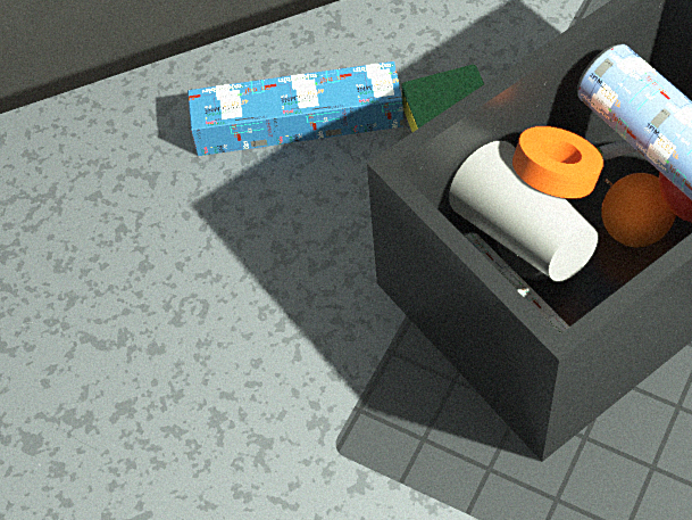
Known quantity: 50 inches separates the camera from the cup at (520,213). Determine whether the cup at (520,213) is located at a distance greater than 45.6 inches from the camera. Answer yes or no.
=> yes
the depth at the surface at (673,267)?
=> 45.5 inches
